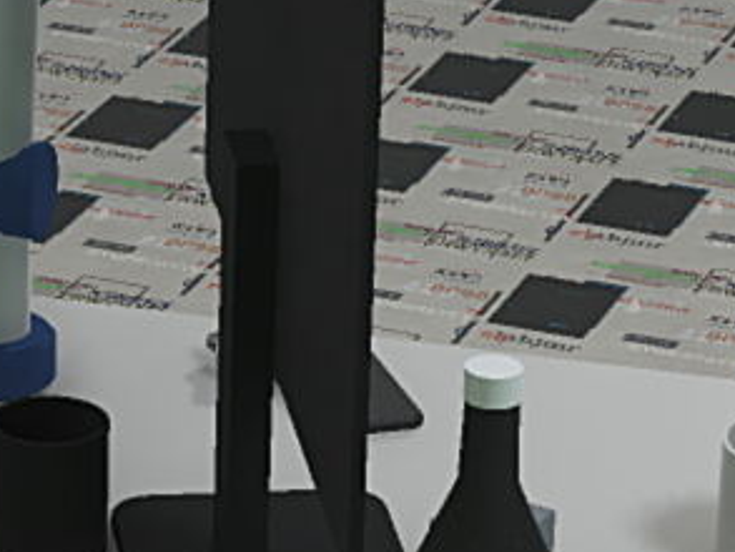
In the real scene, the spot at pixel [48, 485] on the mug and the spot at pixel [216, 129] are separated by 28 centimeters, point to point.
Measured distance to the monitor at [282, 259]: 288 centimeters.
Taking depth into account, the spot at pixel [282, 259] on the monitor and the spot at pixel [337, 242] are 20 centimeters apart.
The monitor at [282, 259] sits 288 centimeters from the camera.
